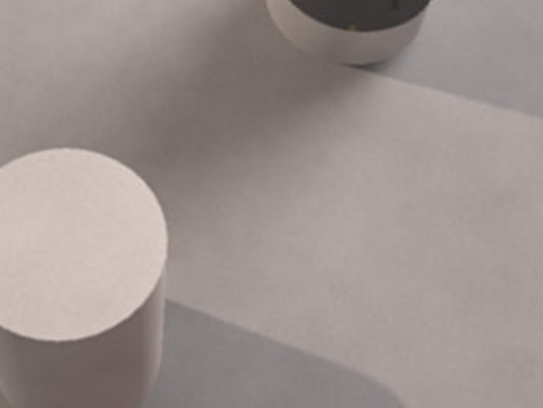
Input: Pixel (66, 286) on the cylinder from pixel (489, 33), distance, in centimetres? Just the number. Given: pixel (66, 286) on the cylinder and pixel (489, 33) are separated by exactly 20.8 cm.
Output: 20.8
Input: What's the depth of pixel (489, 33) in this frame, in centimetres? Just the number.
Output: 40.6
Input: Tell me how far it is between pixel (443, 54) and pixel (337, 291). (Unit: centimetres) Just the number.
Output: 10.1
